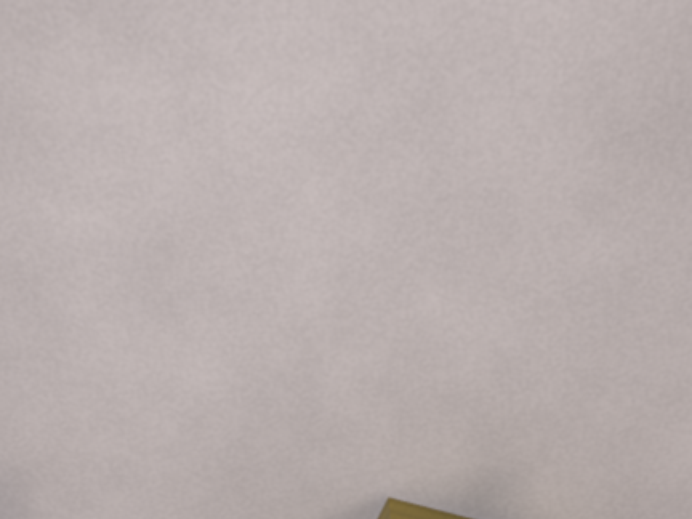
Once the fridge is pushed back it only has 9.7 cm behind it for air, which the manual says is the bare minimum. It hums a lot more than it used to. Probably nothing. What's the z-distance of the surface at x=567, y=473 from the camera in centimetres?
That's 13.1 cm.
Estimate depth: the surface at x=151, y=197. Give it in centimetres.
Depth: 10.6 cm.
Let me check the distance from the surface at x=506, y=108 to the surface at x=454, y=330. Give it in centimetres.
Roughly 3.3 cm in a straight line.
